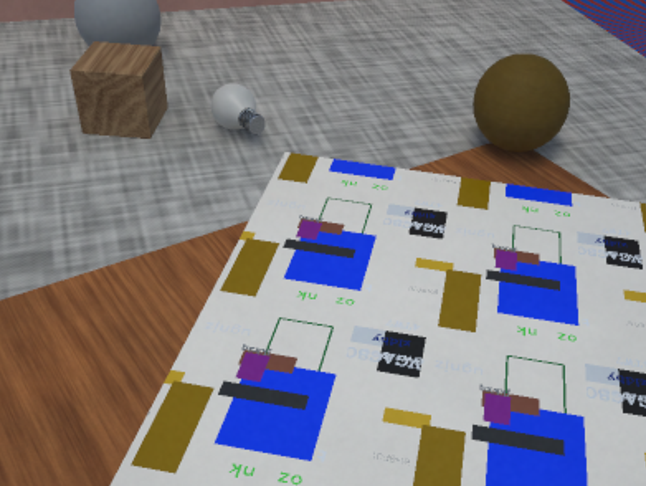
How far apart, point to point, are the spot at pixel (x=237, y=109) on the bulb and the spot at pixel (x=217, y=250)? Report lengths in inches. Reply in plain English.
Around 4.5 inches.
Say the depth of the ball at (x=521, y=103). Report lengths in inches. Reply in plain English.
About 17 inches.
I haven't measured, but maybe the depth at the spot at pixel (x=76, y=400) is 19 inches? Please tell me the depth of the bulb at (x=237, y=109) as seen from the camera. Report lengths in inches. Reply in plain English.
I'd estimate 18.2 inches.
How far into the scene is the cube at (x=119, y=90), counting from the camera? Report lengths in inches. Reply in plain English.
Estimated at 17.7 inches.
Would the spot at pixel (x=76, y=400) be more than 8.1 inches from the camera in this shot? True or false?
True
